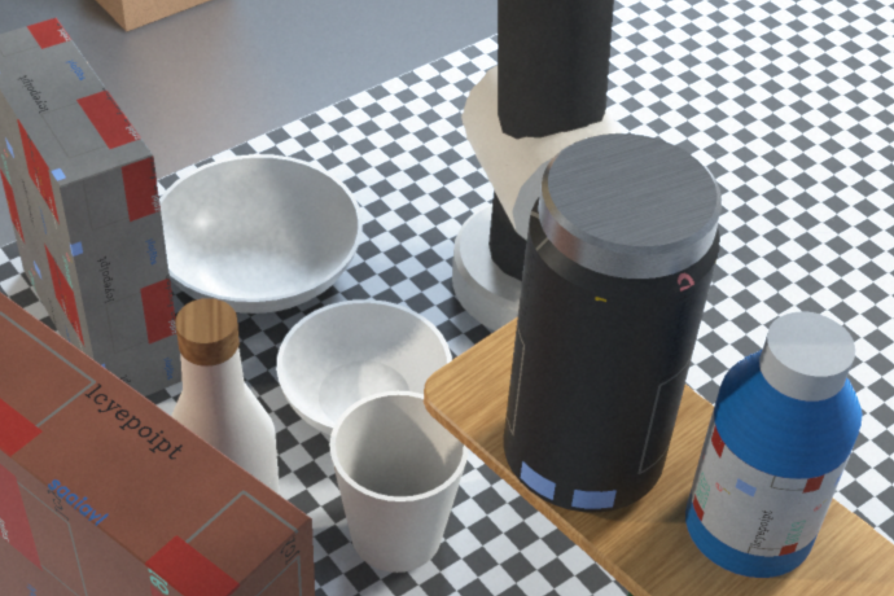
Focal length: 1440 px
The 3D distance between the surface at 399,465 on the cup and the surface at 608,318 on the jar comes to 0.43 metres.
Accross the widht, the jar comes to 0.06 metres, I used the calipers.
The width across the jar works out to 0.06 metres.
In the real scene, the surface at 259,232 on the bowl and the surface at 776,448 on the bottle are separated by 0.59 metres, point to point.
